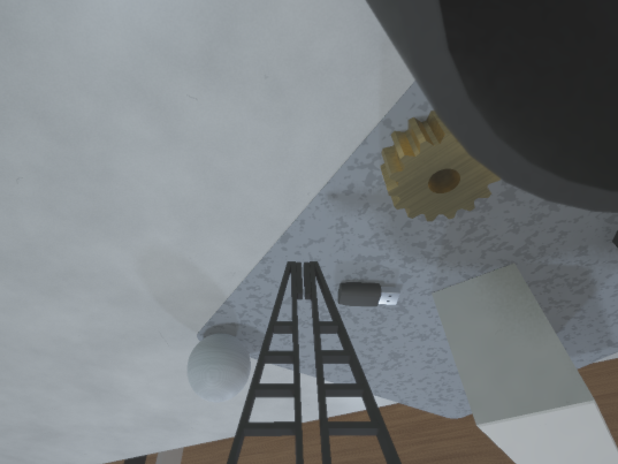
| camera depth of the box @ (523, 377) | 7.6 in. |
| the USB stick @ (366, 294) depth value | 9 in. |
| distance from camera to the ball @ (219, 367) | 9.5 in. |
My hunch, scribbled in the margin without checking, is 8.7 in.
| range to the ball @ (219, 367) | 9.5 in. |
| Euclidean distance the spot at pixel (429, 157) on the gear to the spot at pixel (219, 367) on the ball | 7.1 in. |
